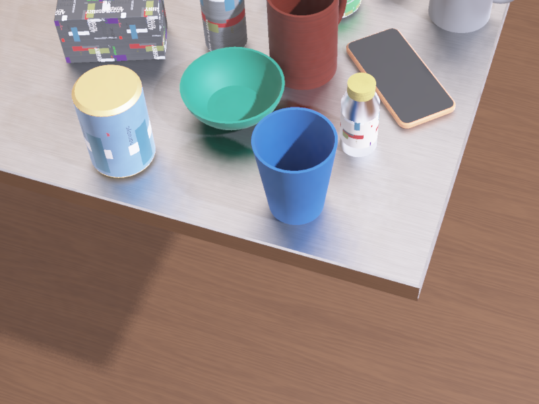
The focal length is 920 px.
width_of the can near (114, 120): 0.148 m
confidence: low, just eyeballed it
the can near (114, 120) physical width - 0.072 m.
